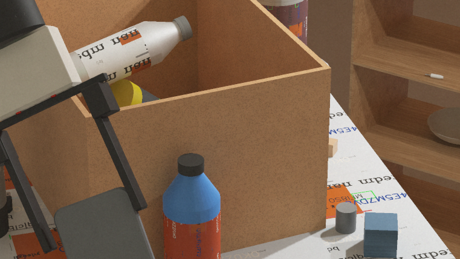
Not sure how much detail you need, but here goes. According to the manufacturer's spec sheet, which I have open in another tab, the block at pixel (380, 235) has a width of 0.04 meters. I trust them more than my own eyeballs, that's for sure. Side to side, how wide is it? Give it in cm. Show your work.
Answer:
Actual size ~ 4.0 cm, as given
There's nothing to calculate: the width is 4.0 cm.
